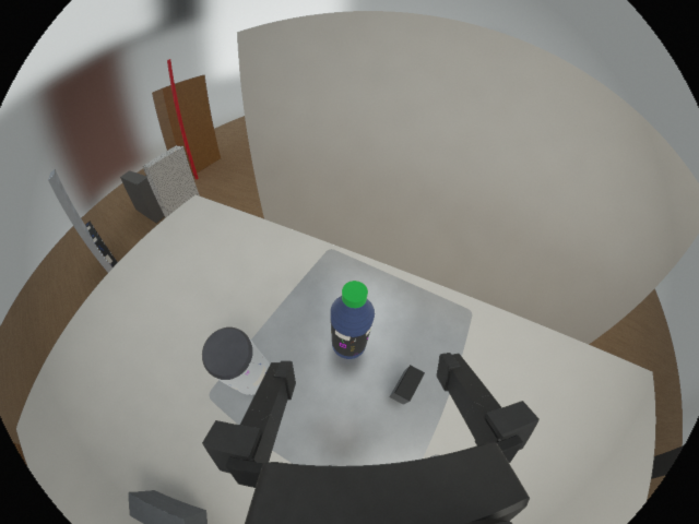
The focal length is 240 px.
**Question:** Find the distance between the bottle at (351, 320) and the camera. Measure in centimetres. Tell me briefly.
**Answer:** Estimated at 28 cm.

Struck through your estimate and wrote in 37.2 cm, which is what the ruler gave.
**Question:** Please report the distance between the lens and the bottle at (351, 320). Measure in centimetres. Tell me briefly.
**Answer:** It's 37.2 cm away.

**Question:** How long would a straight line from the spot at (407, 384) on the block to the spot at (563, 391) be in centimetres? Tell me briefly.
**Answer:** I get 49.9 cm.

